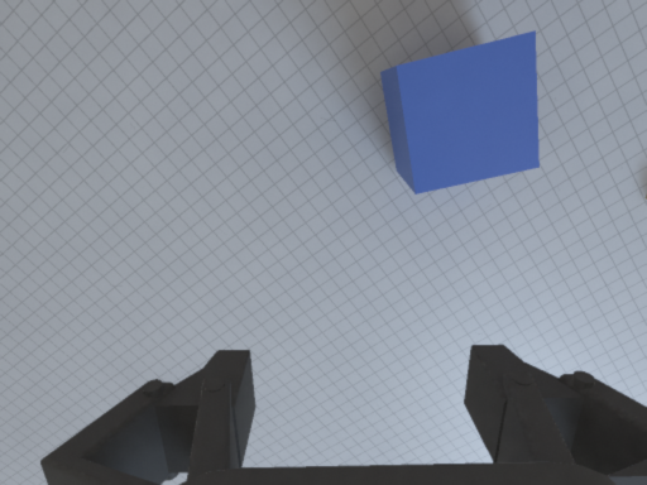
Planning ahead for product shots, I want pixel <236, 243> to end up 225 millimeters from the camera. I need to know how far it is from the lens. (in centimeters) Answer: Approx. 21.2 centimeters.
